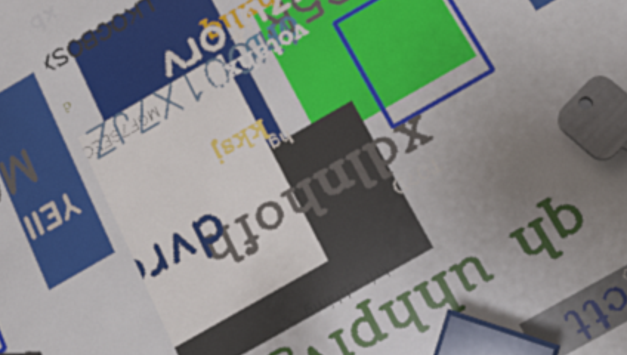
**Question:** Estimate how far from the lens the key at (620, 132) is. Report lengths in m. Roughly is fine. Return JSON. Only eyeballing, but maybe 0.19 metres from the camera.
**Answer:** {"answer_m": 0.23}

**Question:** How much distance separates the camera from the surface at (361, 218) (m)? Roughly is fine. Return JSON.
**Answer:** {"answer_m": 0.25}

